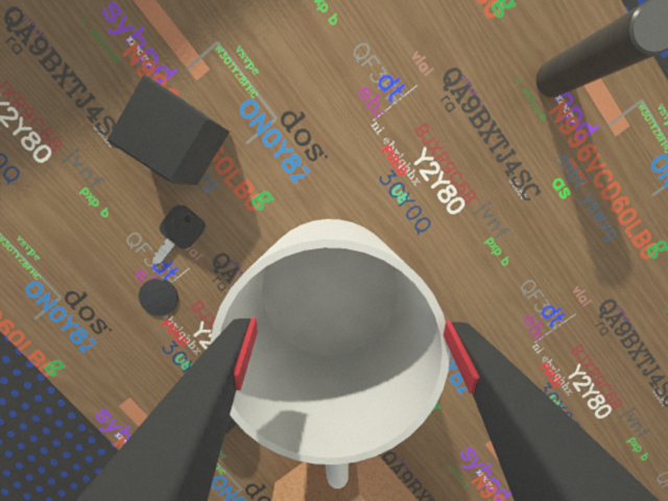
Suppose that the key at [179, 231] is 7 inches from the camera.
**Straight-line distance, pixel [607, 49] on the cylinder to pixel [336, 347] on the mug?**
6.6 inches

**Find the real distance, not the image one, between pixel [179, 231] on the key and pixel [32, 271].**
3.2 inches

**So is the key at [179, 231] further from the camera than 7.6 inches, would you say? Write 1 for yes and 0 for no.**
0

